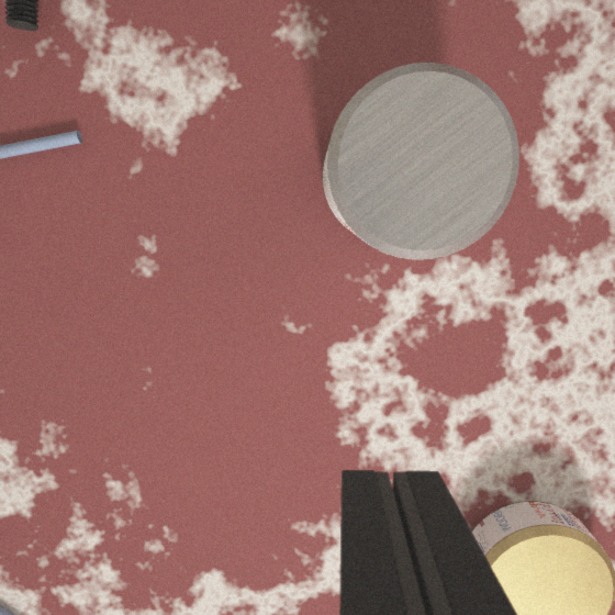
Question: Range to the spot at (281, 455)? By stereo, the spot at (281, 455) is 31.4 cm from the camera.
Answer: 31.4 cm

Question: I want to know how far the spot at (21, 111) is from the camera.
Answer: 28.1 cm

